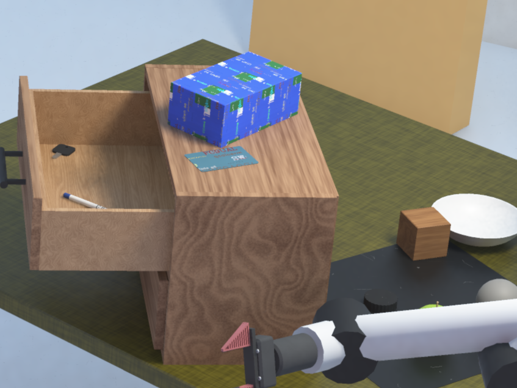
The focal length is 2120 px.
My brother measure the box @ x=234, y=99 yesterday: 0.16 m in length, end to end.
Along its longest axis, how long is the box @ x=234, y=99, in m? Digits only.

0.16

